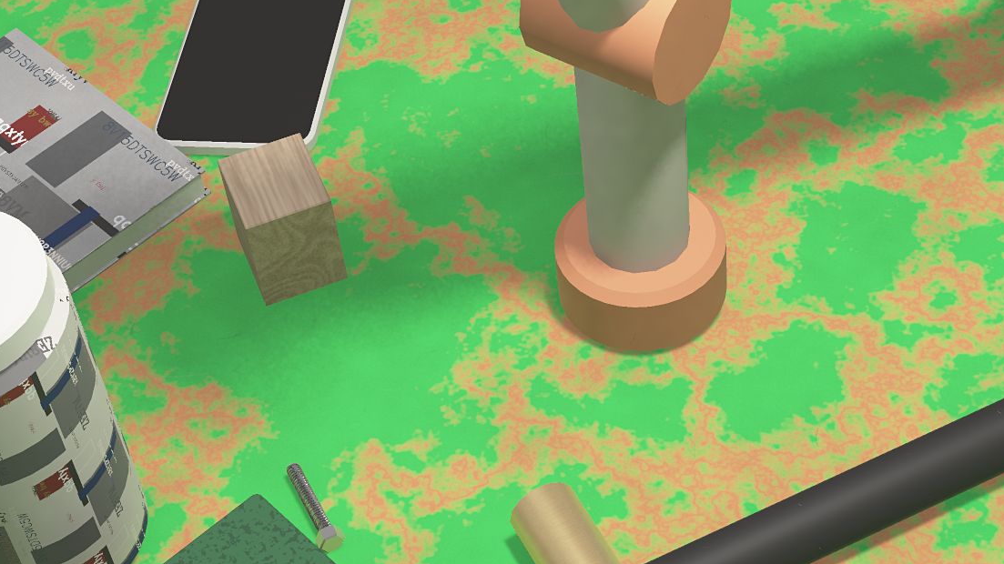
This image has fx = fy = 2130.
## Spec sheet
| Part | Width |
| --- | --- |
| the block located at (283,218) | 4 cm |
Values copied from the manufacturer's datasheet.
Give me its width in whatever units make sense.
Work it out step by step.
Physical size = 4.0 cm (given)
So the width is 4.0 cm.
